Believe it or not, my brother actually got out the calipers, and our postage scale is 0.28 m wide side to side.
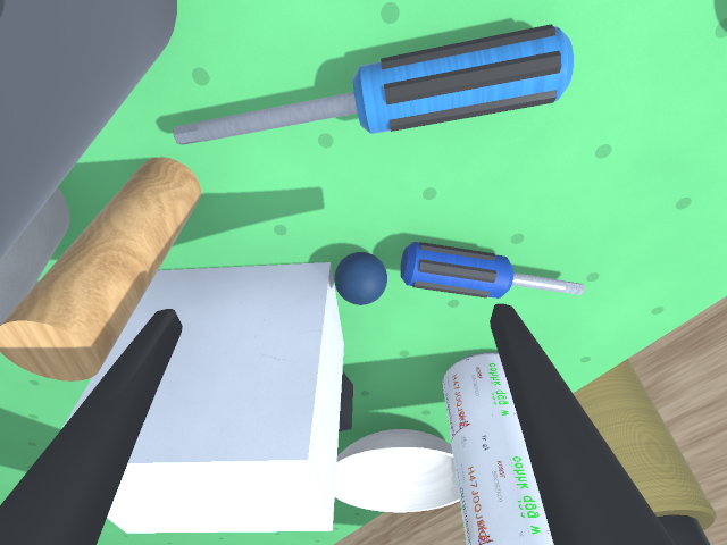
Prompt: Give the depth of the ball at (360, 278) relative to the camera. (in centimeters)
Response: 18.4

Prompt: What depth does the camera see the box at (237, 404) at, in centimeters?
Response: 14.9

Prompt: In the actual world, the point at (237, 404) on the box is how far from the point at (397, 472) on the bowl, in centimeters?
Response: 24.4

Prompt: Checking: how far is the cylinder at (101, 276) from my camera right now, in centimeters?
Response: 12

